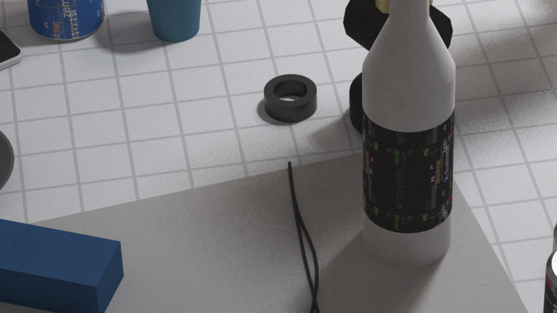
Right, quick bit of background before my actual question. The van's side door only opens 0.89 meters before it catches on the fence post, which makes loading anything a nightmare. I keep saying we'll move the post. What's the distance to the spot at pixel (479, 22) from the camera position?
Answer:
2.13 meters
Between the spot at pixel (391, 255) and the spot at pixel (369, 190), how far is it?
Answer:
0.07 meters
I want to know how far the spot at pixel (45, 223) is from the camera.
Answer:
1.92 meters
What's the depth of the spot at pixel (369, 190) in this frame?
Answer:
1.83 meters
